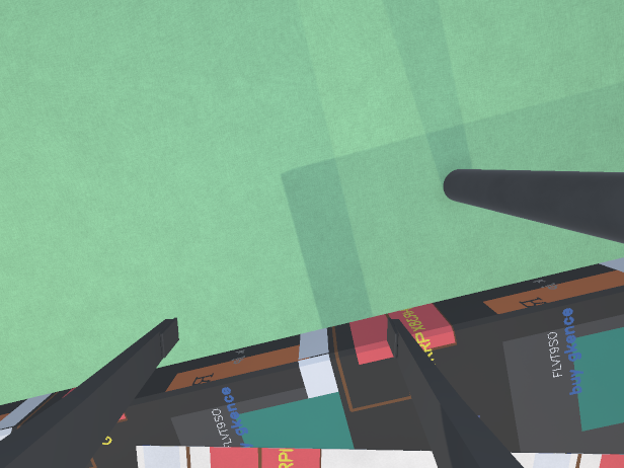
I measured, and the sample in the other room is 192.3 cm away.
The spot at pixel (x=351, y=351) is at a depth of 15.8 cm.
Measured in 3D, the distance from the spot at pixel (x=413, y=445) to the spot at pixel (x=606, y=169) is 111.6 cm.
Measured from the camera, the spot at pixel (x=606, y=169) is 93 cm away.
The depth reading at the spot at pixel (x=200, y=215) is 96.5 cm.
